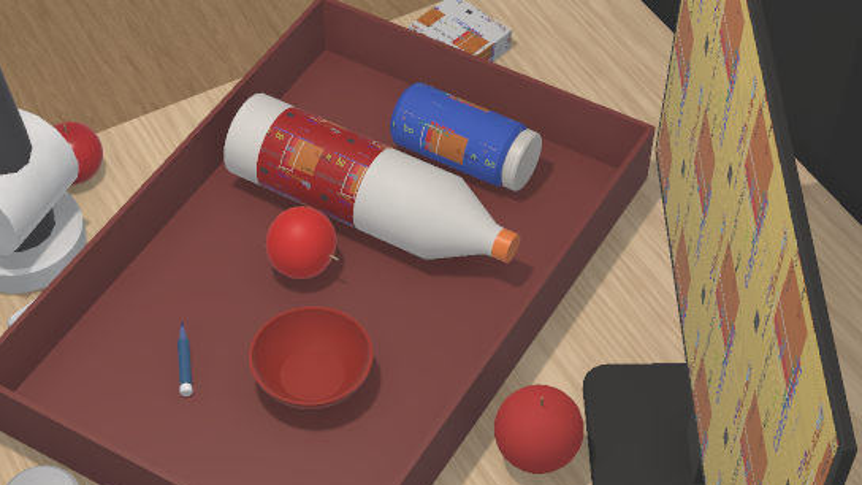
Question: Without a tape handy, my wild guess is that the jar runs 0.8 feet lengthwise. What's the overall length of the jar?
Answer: about 0.5 feet

